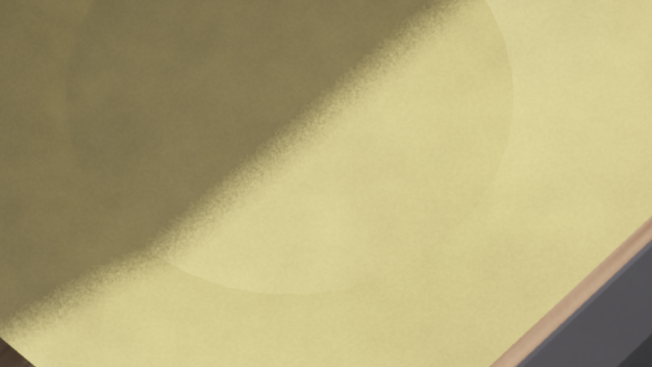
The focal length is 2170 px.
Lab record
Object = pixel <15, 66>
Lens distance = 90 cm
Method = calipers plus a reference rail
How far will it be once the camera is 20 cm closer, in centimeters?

70 cm

